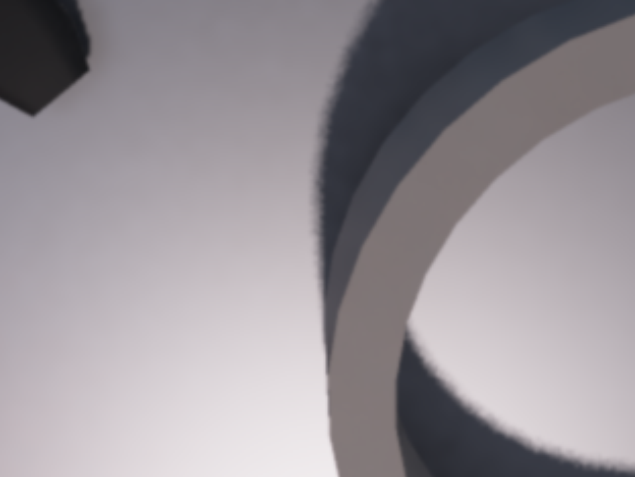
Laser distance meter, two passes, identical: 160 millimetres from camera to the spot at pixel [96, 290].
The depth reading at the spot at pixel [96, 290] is 160 millimetres.
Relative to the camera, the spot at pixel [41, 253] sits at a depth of 159 millimetres.
